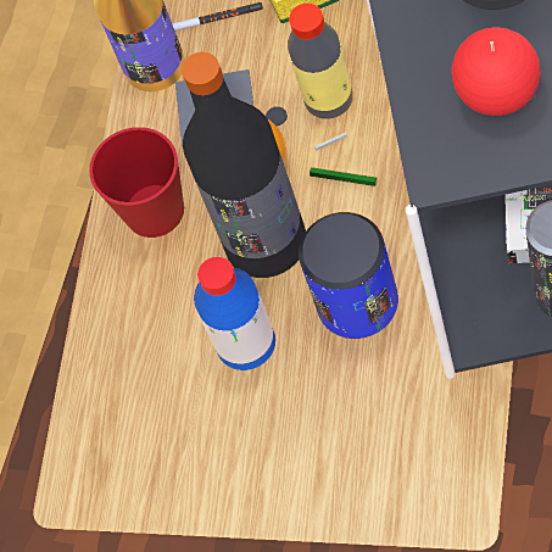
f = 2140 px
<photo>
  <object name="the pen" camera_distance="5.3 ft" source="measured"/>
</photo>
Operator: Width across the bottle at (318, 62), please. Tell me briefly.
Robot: Width-wise, the bottle at (318, 62) comes in at 0.1 ft.
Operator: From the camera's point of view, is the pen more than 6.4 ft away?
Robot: Nope.
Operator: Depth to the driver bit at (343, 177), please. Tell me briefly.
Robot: Seen from the camera, the driver bit at (343, 177) lies at a depth of 5.1 ft.
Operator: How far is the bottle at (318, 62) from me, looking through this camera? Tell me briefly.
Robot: Seen from the camera, the bottle at (318, 62) lies at a depth of 4.9 ft.
